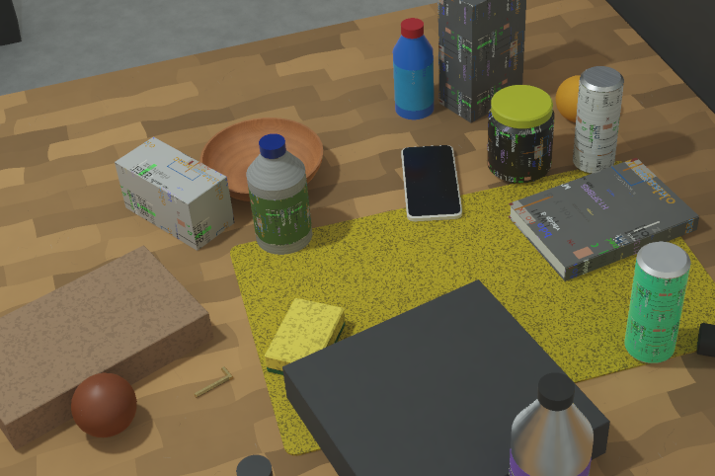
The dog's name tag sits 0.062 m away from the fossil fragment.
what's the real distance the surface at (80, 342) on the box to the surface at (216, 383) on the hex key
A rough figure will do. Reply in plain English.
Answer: The segment joining the surface at (80, 342) on the box and the surface at (216, 383) on the hex key has a length of 0.15 m.
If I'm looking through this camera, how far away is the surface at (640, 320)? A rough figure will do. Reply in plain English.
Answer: The depth of the surface at (640, 320) is 1.17 m.
